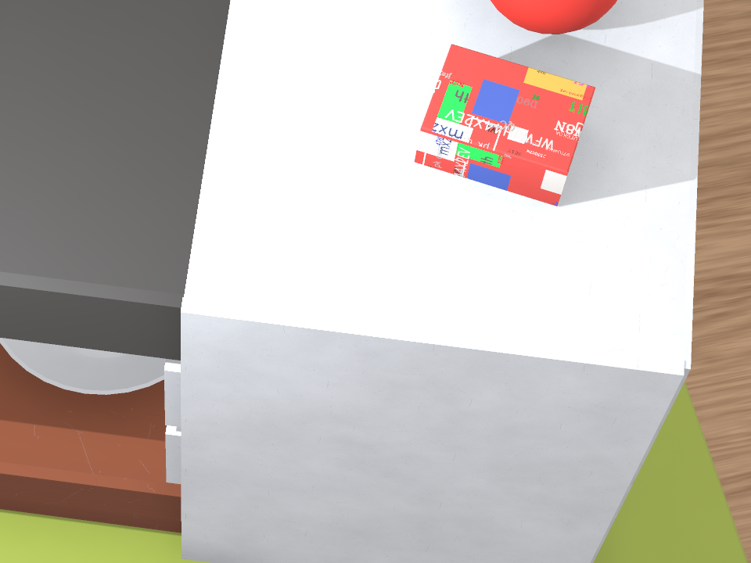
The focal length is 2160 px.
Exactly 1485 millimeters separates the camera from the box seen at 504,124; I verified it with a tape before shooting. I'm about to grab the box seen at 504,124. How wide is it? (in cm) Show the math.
Distance from the camera = 148.5 cm (given)
Opposite edges: (430, 101), (576, 146)
Size in pixels = sqrt((576 - 430)^2 + (146 - 101)^2) = 153 px
True size = distance from the camera * size in pixels / focal length = 148.5 * 153 / 2160 = 10.5 cm
